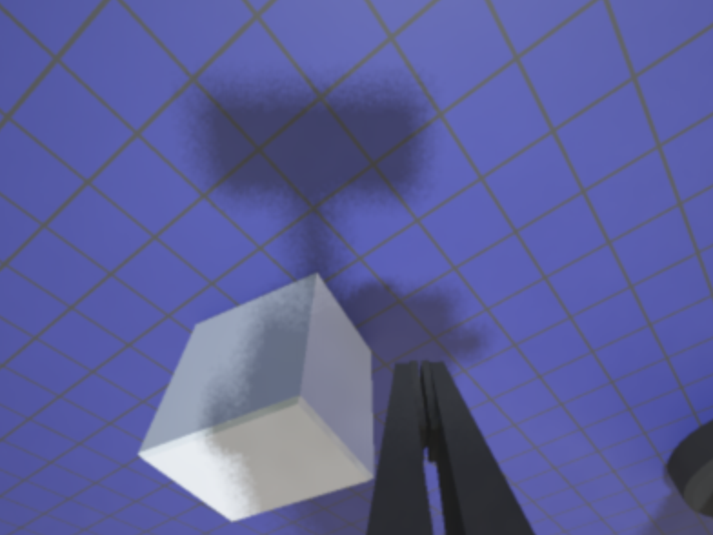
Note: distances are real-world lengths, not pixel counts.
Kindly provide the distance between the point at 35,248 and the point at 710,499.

0.348 m.

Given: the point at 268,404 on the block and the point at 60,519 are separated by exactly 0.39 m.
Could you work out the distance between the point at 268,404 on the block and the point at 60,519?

0.39 m.

